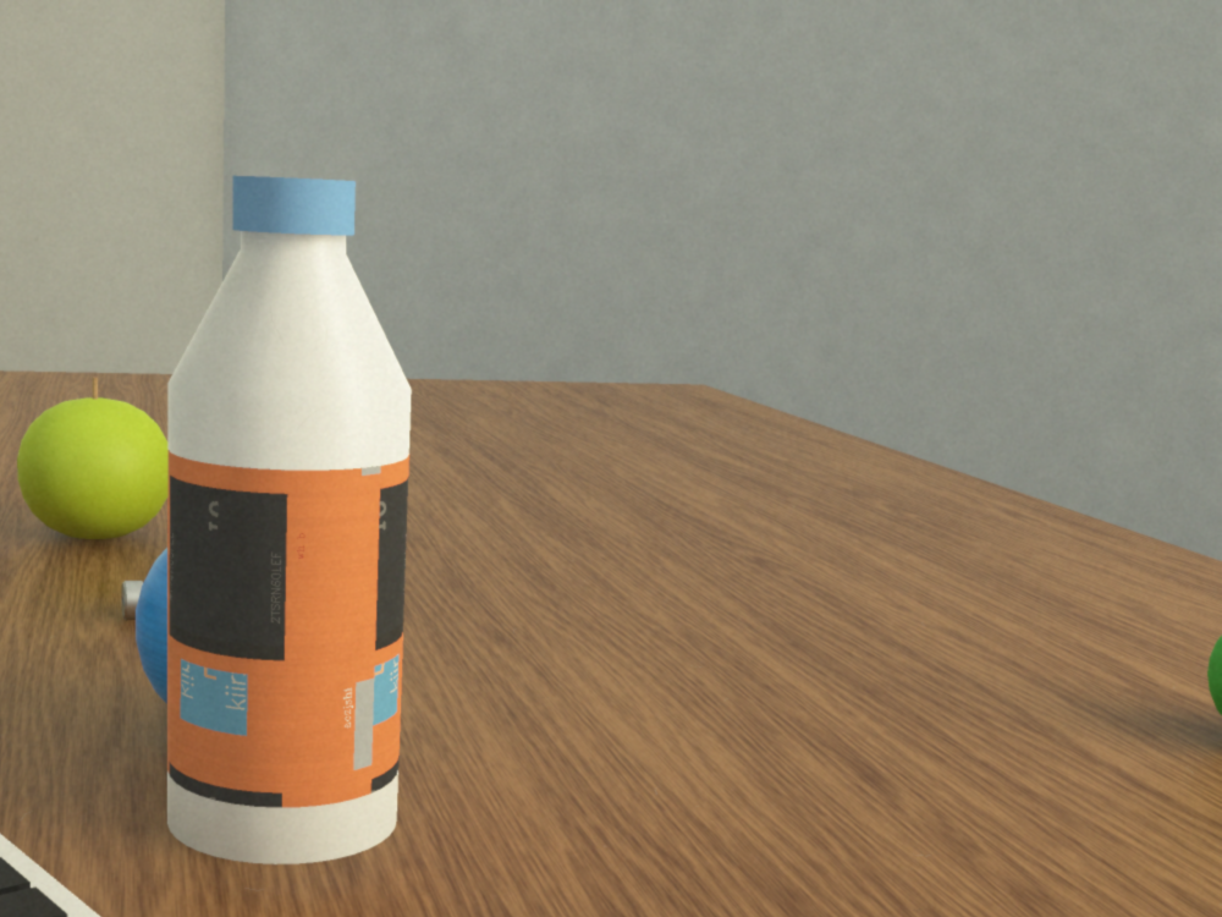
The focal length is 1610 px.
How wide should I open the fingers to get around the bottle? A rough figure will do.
6 centimetres
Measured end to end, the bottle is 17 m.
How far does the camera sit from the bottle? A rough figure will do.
38 centimetres
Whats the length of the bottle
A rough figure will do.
About 17 centimetres, going by the photo. Is 17 m a typo?
